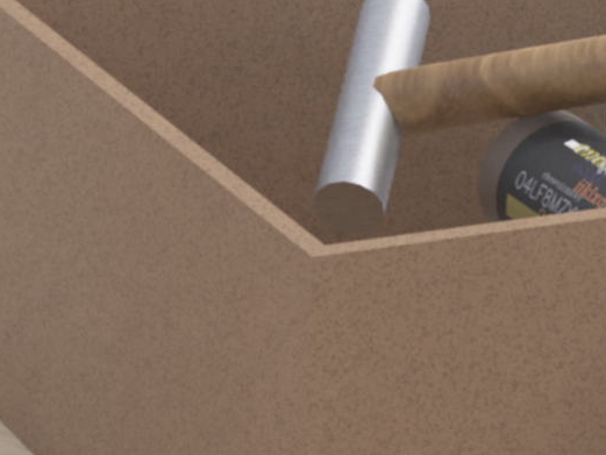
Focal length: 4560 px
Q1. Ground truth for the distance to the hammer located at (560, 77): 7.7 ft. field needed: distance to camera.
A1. 7.7 ft

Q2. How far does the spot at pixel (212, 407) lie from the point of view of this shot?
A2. about 7.2 ft

